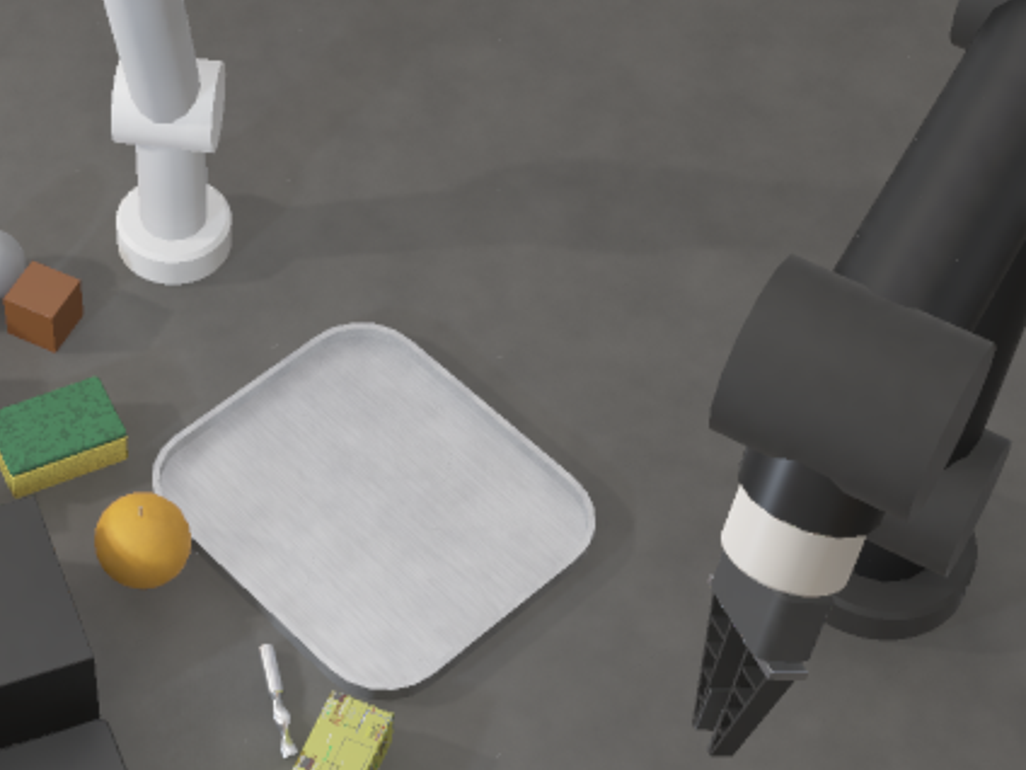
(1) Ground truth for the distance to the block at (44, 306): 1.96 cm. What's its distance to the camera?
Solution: Roughly 1.96 m. The 1.96 cm figure must have the wrong number or unit.
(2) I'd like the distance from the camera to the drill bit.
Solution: Around 1.77 m.
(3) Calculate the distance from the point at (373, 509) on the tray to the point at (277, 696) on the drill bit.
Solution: Looks like 0.18 m.
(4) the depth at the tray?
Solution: That's 1.88 m.
